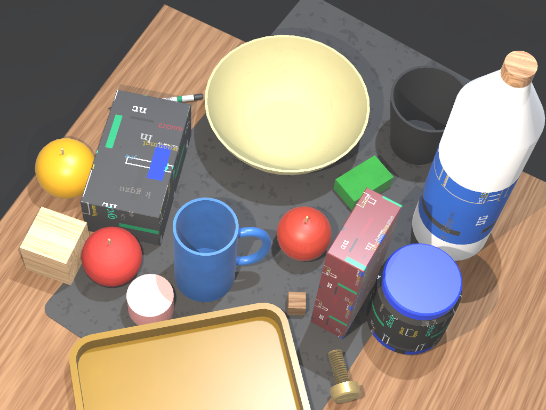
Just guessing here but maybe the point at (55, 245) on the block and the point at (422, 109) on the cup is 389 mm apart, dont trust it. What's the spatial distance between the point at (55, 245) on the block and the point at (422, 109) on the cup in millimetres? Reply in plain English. Roughly 462 mm.
